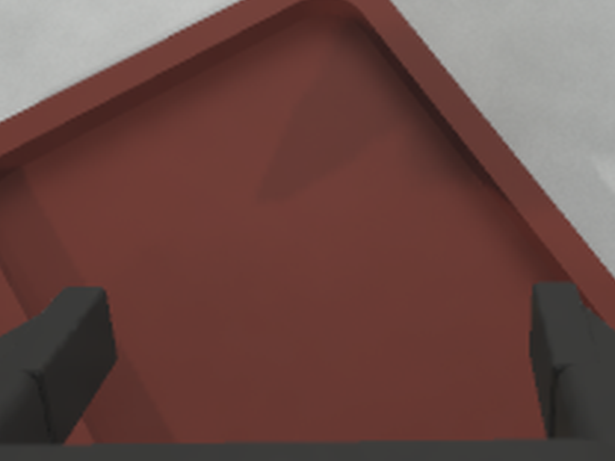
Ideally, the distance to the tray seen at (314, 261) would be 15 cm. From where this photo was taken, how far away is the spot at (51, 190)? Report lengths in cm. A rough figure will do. 20 cm
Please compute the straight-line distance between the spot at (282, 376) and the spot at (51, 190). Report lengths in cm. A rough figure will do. 7 cm
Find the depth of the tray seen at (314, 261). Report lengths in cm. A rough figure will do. 19 cm
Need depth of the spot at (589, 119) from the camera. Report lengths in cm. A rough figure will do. 20 cm
